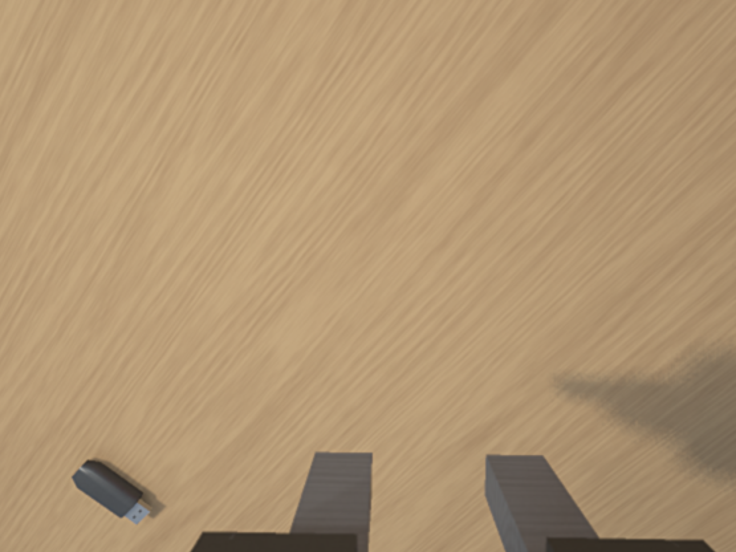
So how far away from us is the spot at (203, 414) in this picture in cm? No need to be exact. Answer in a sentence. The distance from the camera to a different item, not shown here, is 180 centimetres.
It's about 25 centimetres away.
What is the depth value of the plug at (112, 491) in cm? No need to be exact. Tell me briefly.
26 centimetres from the camera.
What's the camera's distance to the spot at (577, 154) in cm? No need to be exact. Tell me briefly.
Roughly 18 centimetres from the viewpoint.
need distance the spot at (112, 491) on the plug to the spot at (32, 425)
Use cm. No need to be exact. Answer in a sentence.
The distance is about 6 centimetres.
